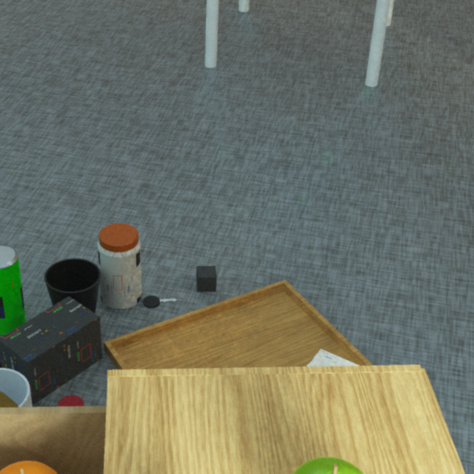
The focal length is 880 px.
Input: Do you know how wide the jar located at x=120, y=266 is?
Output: About 2.5 inches across.
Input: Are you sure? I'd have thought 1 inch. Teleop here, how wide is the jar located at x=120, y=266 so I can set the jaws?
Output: Just about 2.5 inches.
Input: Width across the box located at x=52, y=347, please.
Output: Looks like 5.3 inches.
